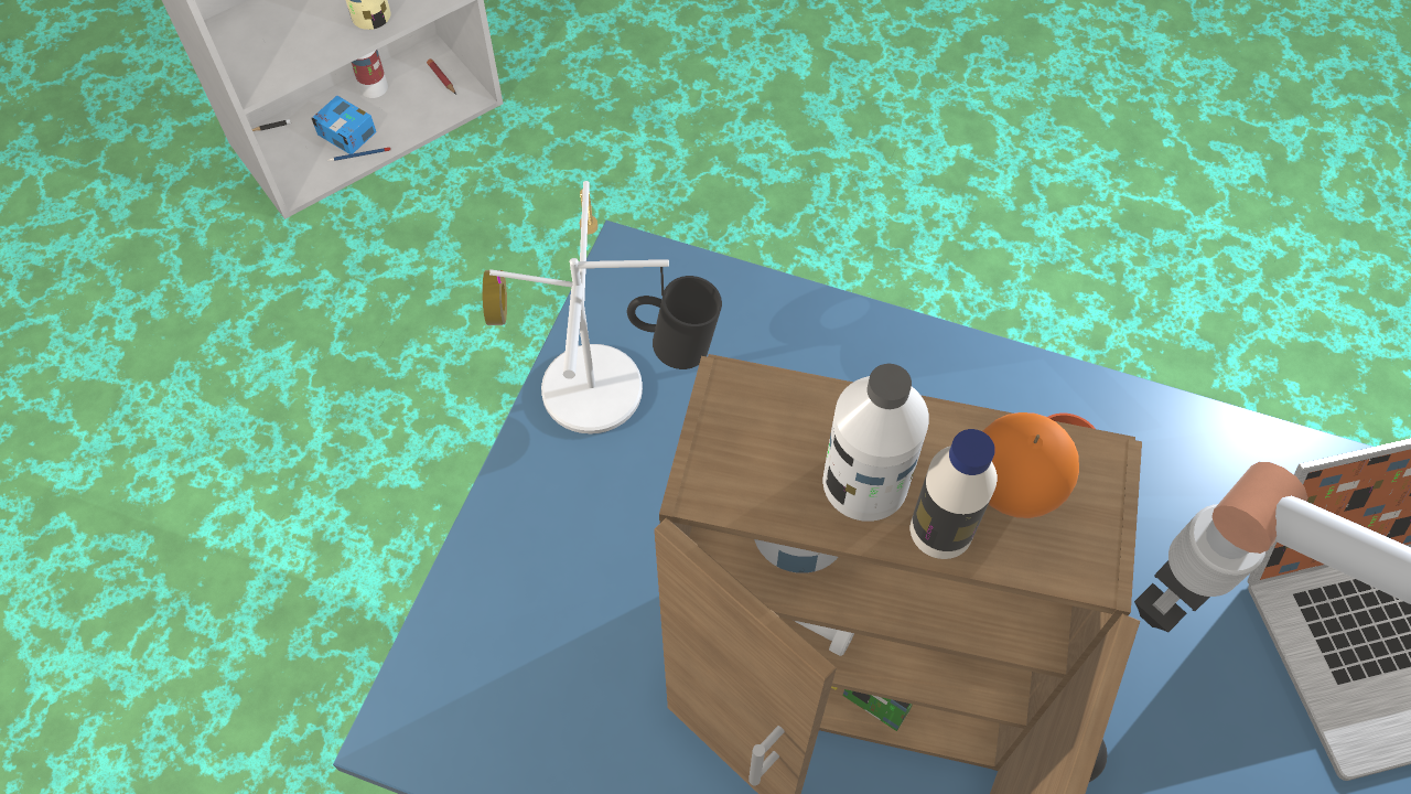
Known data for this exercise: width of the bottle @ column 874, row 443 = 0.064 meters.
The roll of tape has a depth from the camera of 1.438 meters.
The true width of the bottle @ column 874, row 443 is 0.064 meters.
